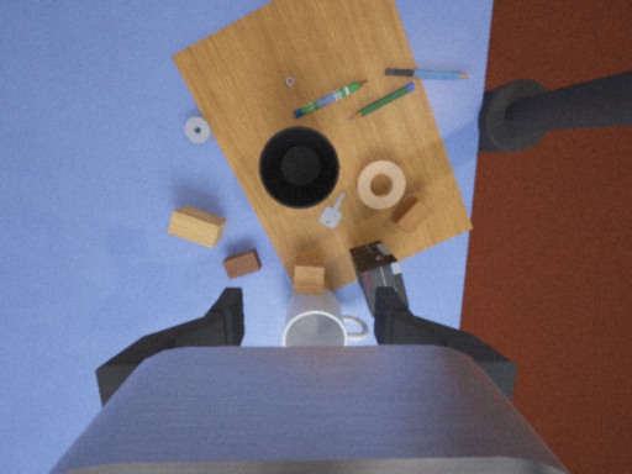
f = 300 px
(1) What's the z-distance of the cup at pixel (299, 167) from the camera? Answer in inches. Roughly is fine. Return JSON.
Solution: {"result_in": 16}
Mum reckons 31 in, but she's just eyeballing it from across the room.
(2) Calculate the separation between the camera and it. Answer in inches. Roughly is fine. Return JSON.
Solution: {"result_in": 16}
